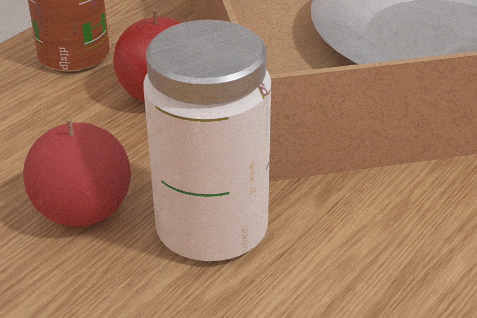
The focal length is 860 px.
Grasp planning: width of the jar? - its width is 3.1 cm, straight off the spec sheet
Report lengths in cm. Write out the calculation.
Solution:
Physical size = 3.1 cm (your figure)
No estimate is needed, so the answer is 3.1 cm.
